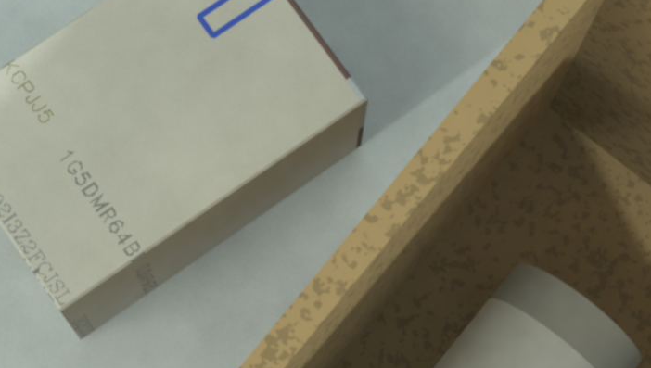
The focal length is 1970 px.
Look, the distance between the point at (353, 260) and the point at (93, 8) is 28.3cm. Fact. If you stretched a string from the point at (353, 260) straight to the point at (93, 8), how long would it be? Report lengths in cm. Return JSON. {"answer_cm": 28.3}
